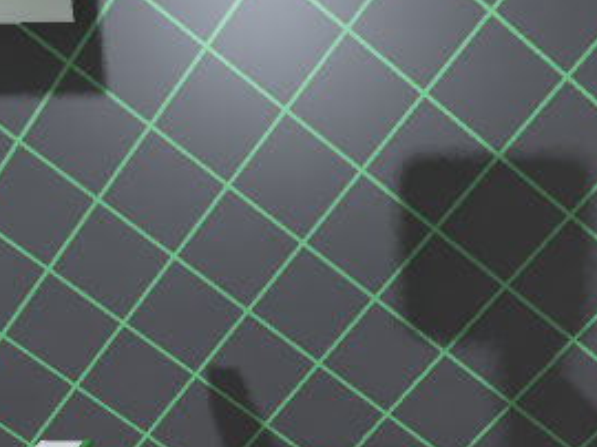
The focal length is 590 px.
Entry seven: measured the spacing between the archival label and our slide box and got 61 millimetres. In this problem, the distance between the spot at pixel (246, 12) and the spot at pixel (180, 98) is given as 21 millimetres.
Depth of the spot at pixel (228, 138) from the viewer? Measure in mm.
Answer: 119 millimetres
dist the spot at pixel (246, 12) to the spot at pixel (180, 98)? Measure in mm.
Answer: 21 millimetres
